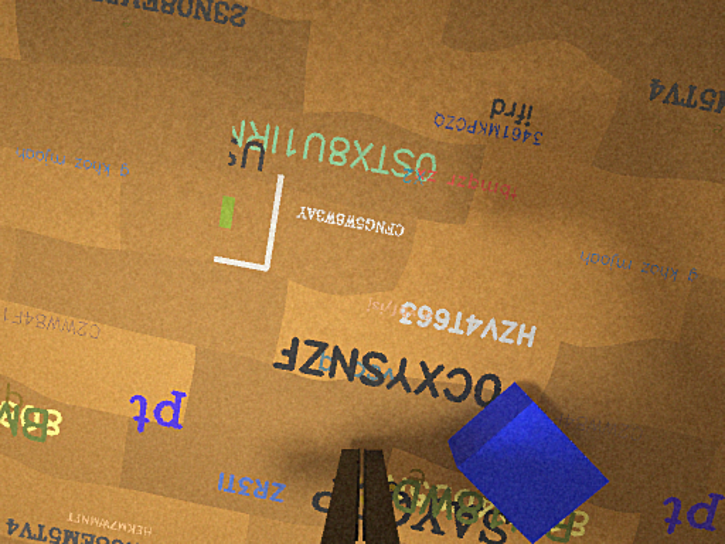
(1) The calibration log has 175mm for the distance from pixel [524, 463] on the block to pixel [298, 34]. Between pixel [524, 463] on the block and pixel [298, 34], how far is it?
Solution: 175mm
